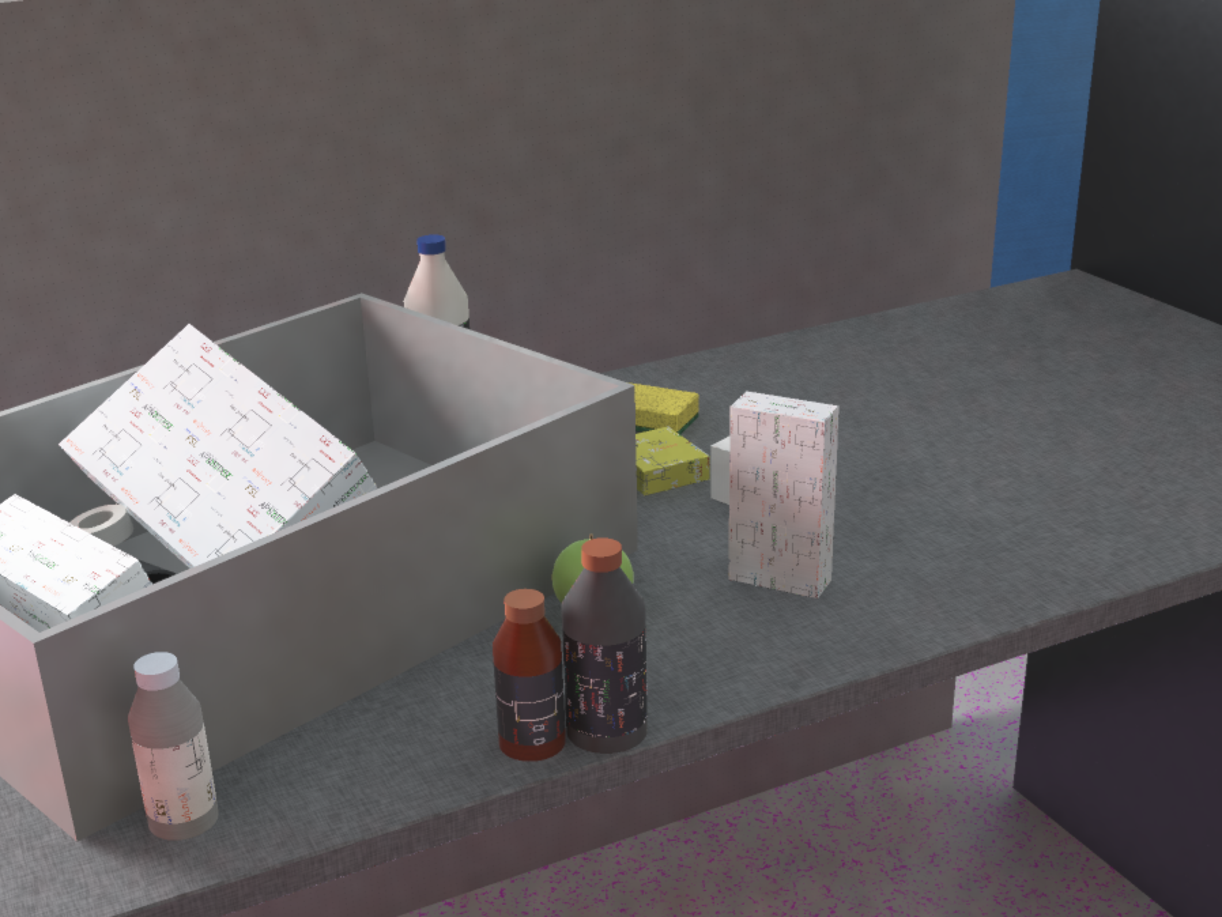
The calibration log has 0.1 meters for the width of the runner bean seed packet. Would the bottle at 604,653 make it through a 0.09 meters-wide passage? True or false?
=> True
